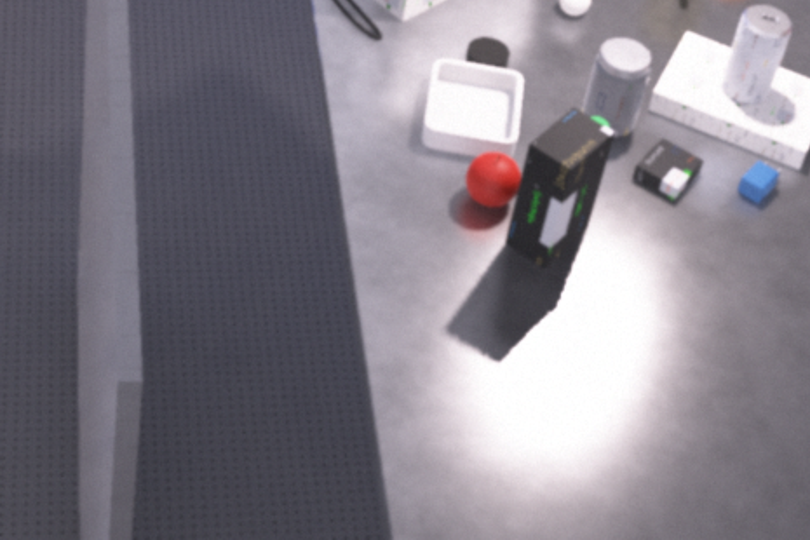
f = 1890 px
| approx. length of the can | 0.13 m. |
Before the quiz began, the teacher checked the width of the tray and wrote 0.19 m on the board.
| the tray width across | 0.19 m. |
